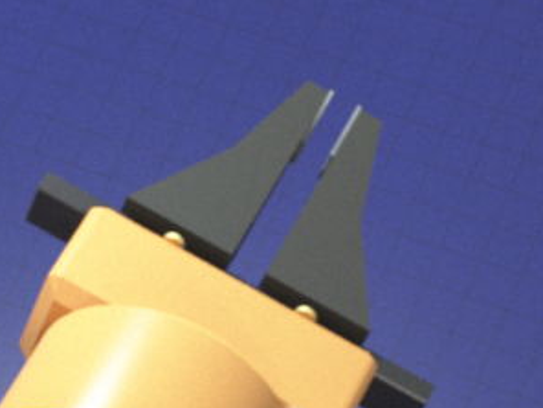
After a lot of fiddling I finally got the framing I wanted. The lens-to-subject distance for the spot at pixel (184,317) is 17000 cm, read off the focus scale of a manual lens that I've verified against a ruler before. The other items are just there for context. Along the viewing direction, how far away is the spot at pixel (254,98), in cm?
99 cm
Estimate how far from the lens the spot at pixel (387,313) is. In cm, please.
94 cm
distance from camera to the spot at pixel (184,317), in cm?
Roughly 65 cm. The 17000 cm figure must have the wrong number or unit.
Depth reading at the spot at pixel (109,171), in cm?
97 cm
